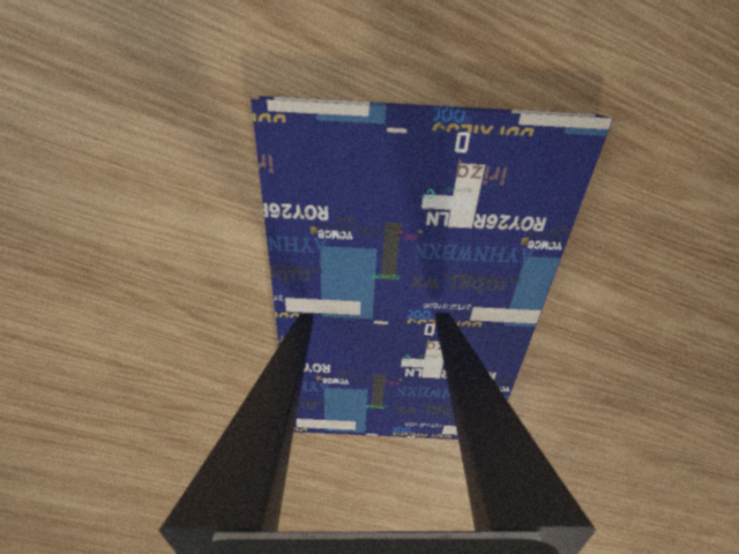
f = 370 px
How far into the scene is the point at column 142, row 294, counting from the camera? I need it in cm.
approx. 20.7 centimetres
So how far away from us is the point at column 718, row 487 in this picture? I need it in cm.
approx. 29.9 centimetres
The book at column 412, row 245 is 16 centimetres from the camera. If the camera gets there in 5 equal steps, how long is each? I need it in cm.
3.2 centimetres
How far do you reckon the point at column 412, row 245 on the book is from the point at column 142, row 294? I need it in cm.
approx. 14.2 centimetres
